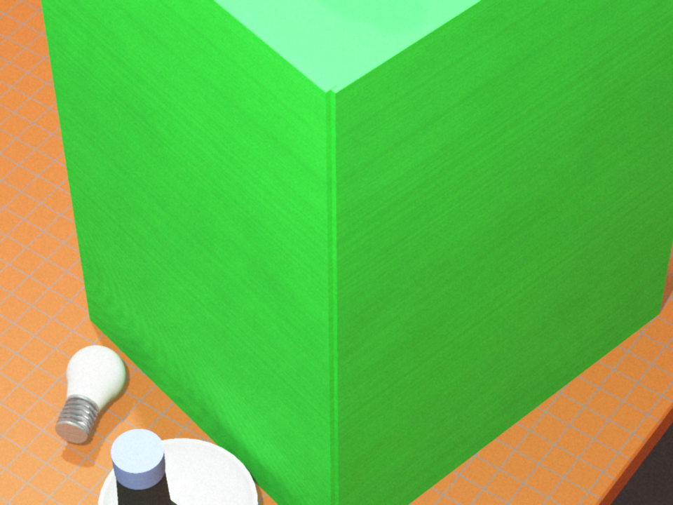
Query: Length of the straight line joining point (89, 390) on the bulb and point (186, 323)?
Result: 116 millimeters
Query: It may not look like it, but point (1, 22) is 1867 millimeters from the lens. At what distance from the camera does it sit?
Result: 1867 millimeters
